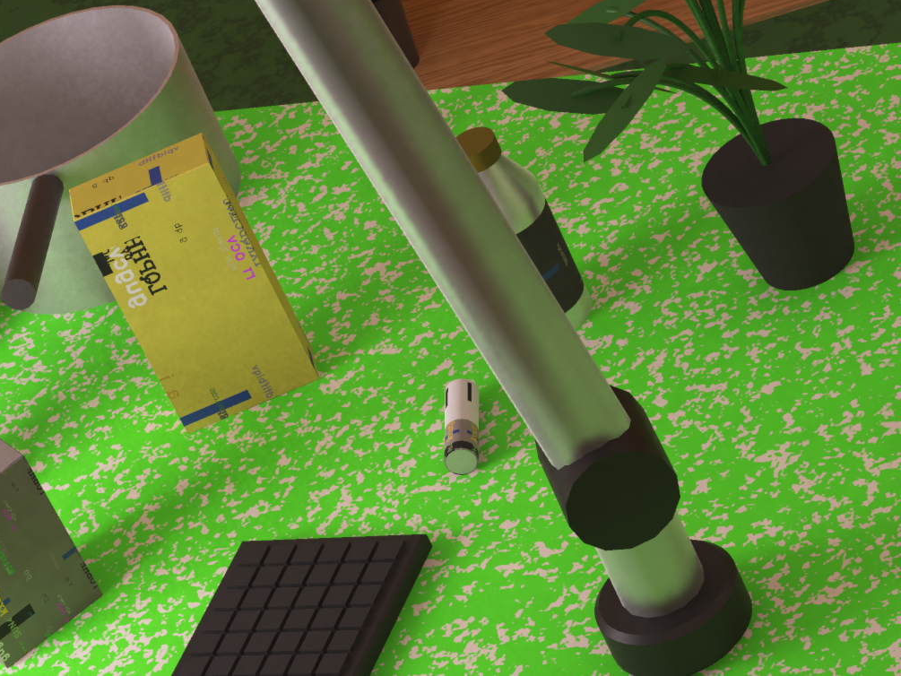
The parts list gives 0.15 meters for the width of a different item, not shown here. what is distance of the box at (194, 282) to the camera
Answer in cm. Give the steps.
Actual size ≈ 9.6 cm
Endpoints: (126, 318), (262, 249)
Size in pixels = √((262 - 126)² + (318 - 249)²) = 153 px
Focal length ≈ 4240 px
Distance = focal length · actual size / size in pixels = 4240 · 9.6 / 153 = 266.0 cm
